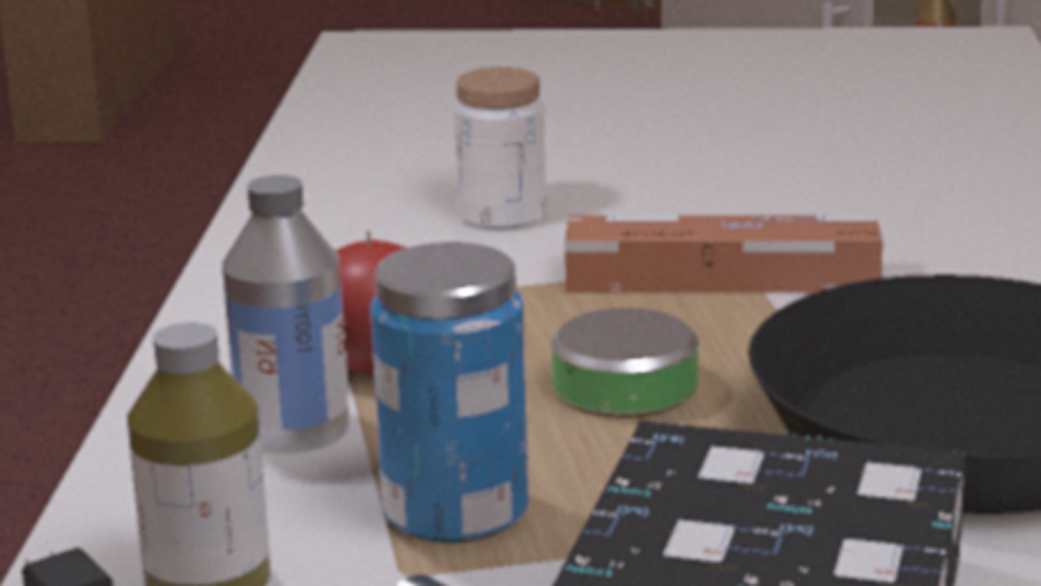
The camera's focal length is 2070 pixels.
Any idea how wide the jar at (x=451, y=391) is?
7.2 cm
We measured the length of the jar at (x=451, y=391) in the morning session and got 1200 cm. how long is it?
1200 cm can't be right. It looks like about 14.9 cm.
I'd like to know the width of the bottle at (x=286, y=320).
6.3 cm
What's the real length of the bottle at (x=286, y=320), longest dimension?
15.4 cm
